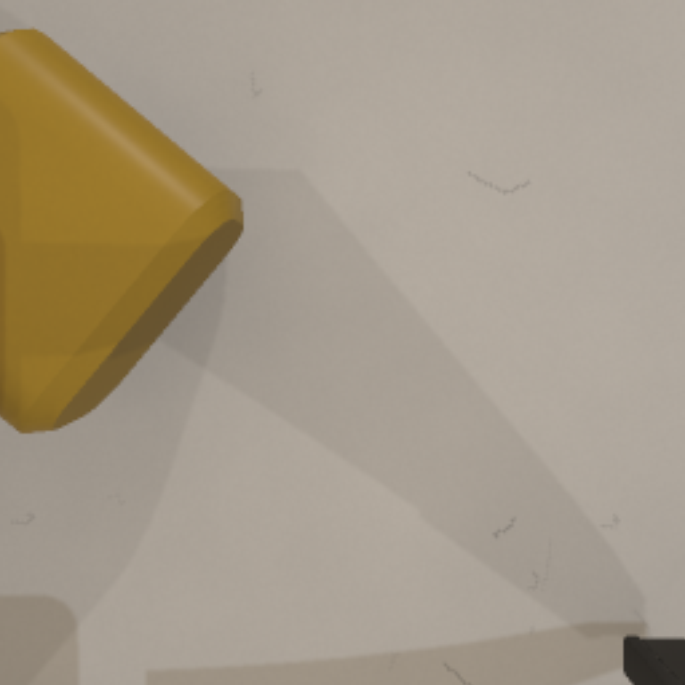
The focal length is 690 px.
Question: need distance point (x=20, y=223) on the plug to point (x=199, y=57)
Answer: ~0.039 metres

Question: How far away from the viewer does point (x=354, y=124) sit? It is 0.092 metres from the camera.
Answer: 0.092 metres

